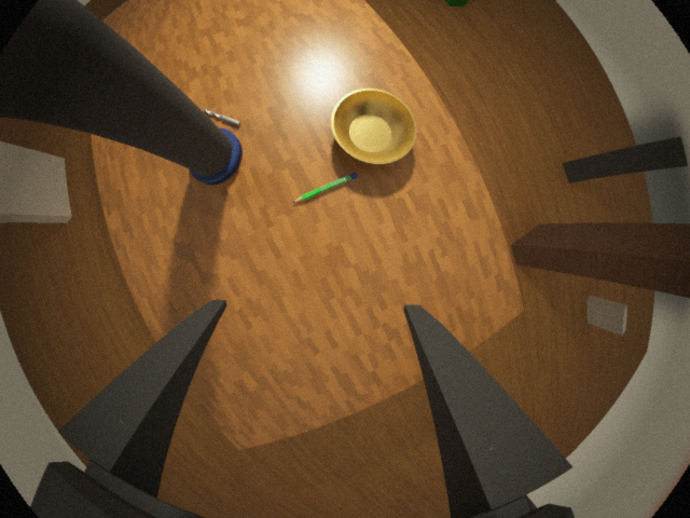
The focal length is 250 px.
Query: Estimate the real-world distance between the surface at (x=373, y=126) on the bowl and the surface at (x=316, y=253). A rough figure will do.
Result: 22 cm.
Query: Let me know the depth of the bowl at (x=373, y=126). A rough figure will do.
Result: 35 cm.
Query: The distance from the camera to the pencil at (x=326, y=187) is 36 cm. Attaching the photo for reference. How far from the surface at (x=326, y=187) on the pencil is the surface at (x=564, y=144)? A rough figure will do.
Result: 227 cm.
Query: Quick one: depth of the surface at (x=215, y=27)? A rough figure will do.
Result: 31 cm.
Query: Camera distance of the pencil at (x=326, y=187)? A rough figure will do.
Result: 36 cm.
